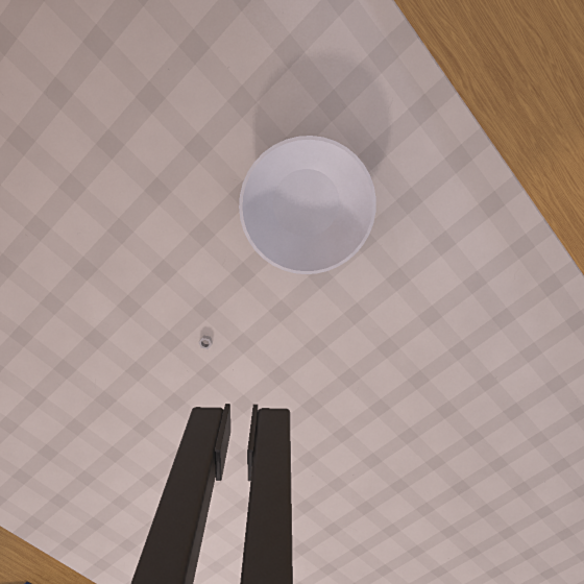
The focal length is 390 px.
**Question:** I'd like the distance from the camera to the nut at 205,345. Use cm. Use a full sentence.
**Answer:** Along the camera's viewing axis, the nut at 205,345 is 43.6 centimeters out.

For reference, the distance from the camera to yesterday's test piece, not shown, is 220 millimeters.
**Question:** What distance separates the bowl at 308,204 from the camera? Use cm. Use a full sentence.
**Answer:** The distance between the lens and the bowl at 308,204 is 38.1 centimeters.

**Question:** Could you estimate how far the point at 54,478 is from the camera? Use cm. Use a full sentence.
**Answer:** Measured from the camera, the point at 54,478 is 50.7 centimeters away.

